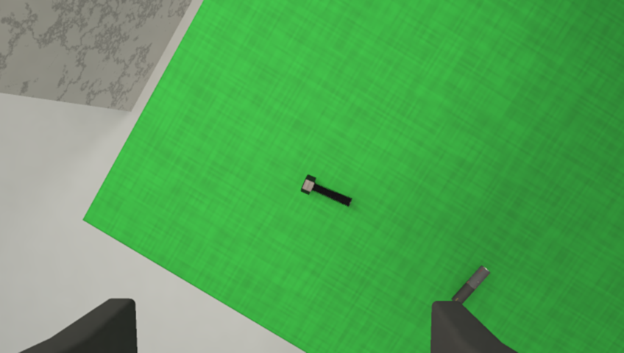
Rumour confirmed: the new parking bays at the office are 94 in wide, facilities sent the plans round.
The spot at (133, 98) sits 44.1 in from the camera.
